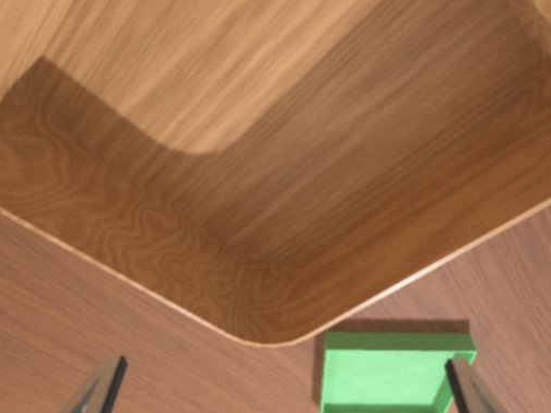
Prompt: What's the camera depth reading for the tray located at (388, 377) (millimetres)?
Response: The tray located at (388, 377) sits about 426 mm away.

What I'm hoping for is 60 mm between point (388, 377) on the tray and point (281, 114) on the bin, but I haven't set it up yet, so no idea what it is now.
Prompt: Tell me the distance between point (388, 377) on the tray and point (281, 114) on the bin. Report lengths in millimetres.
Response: About 340 mm, straight-line.

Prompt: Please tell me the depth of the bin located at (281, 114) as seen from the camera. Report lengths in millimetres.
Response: It's roughly 242 mm from the lens.

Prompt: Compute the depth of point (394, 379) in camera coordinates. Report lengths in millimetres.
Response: Maybe 428 mm.

